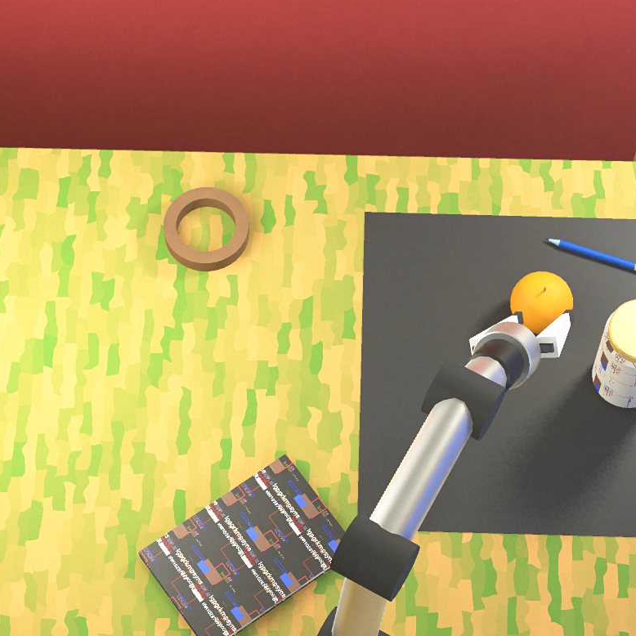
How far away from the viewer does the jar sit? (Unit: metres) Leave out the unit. 2.49
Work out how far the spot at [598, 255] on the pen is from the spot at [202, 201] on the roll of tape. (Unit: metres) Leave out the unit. 0.51
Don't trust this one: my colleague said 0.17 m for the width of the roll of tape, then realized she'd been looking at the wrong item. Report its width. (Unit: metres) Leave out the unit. 0.11
